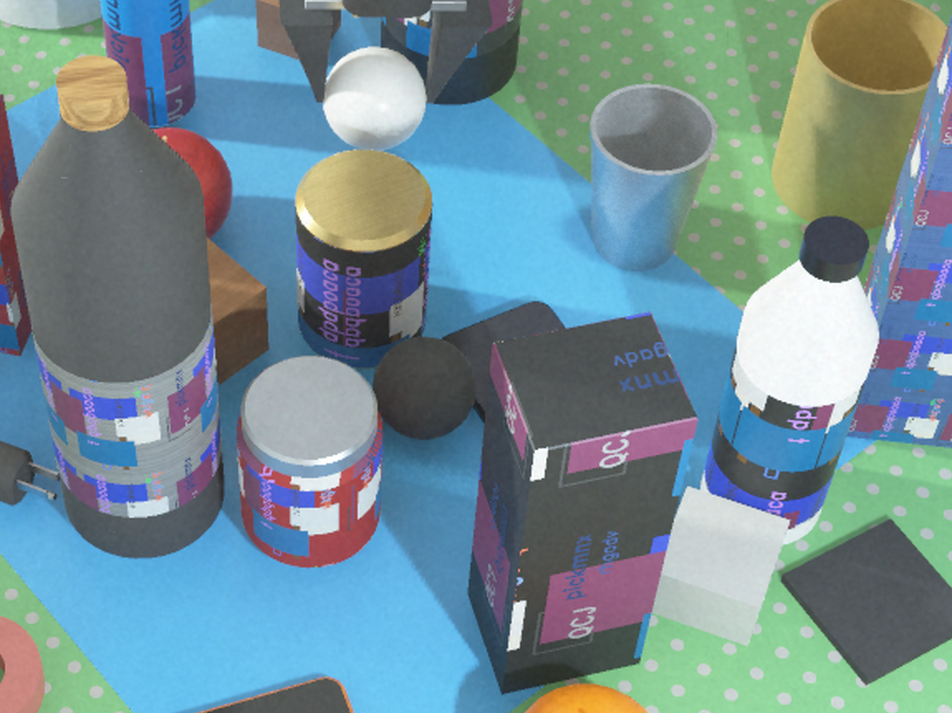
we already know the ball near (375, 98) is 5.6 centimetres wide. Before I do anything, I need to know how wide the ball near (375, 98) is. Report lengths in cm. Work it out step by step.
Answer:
Real size = 5.6 cm (your figure)
Answer: 5.6 cm
